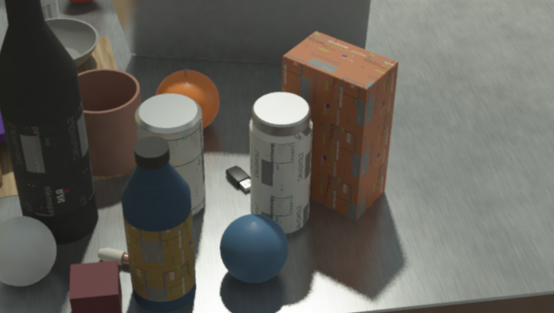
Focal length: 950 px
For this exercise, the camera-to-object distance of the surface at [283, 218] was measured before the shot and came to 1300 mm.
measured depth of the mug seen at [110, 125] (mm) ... 1366
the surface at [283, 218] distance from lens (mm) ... 1300
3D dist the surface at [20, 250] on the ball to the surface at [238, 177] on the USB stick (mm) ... 352
